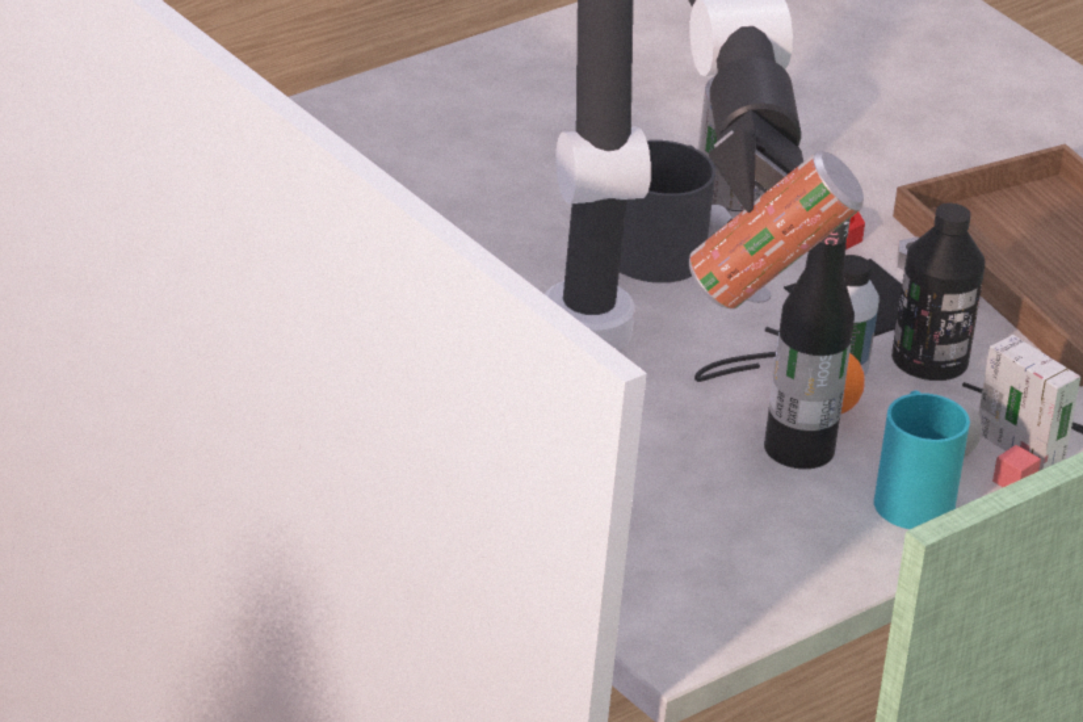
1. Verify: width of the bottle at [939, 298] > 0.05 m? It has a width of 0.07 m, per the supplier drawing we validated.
Yes.
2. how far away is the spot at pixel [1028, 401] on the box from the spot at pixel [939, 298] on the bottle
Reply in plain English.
It comes to 0.14 m.
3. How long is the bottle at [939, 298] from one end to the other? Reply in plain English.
0.17 m.
